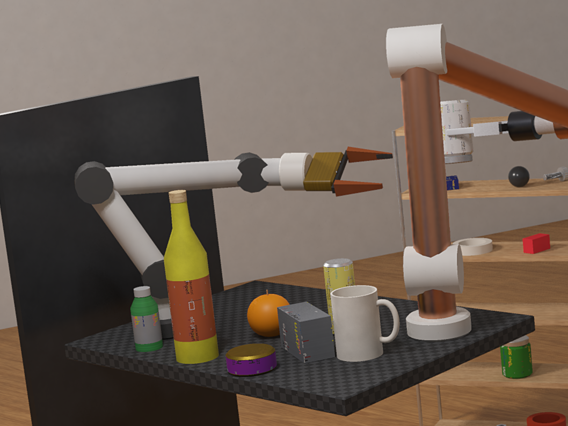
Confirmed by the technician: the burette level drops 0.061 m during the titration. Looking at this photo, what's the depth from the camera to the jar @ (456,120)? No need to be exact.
3 m.
